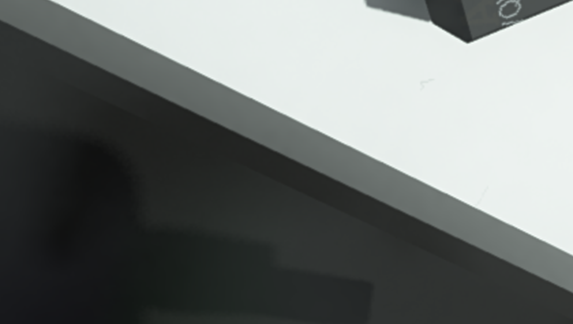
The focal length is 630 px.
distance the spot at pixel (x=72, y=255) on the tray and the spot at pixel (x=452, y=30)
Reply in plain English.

It comes to 96 mm.

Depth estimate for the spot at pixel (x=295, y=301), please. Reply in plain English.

The spot at pixel (x=295, y=301) sits about 154 mm away.

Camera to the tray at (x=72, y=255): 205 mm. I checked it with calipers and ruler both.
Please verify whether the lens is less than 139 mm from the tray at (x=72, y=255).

no

